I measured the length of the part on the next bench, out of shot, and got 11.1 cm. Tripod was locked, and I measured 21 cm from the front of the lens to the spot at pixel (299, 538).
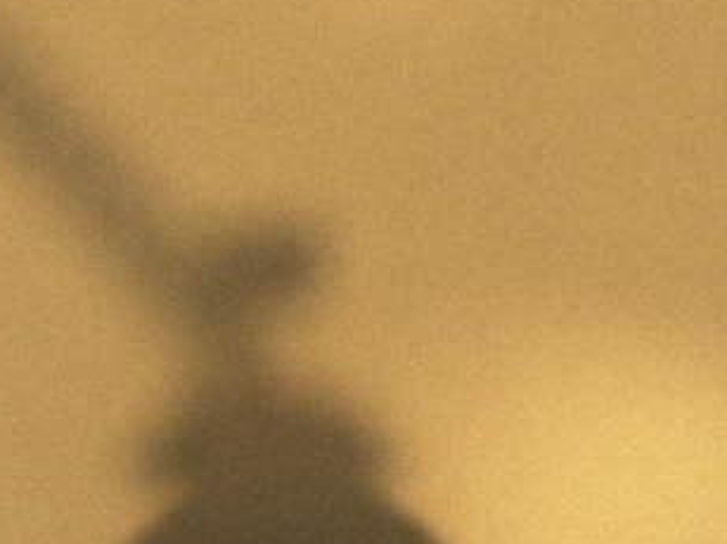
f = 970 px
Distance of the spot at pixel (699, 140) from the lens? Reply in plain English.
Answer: That's 21.8 cm.
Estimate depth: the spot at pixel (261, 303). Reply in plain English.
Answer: The depth is 20.9 cm.
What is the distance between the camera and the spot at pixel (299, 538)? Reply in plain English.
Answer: According to the information above, 21 cm.
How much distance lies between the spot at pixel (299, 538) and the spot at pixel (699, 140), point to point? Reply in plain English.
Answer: I get 12.4 cm.
